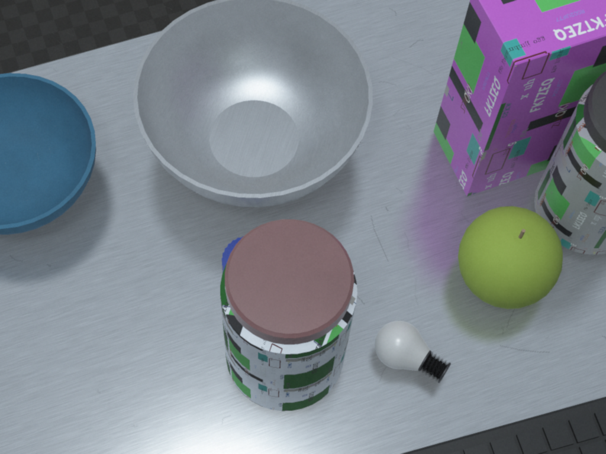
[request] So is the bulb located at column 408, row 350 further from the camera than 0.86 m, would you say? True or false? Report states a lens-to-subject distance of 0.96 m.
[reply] True
